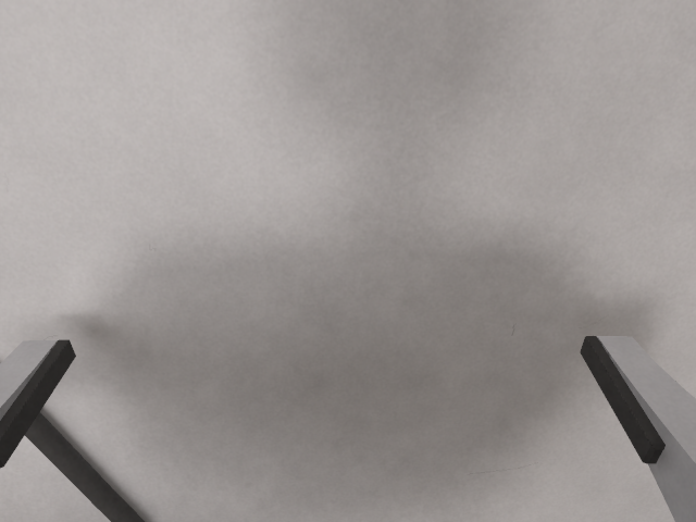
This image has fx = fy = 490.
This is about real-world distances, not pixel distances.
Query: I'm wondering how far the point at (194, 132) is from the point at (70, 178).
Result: Approximately 24 millimetres.
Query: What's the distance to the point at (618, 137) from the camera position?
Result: Approximately 93 millimetres.
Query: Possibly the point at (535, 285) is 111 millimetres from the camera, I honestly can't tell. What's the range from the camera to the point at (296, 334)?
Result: Approximately 106 millimetres.
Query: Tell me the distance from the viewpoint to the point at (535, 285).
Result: Approximately 105 millimetres.
